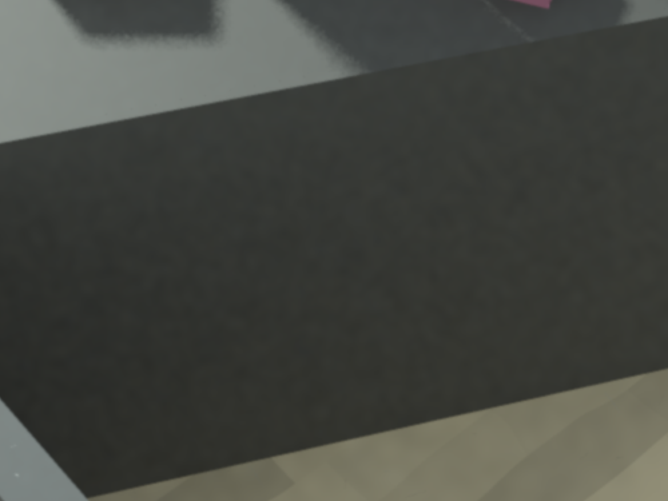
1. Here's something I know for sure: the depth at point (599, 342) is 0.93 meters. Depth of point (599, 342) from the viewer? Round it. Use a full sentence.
The range from the camera to point (599, 342) is 0.93 meters.
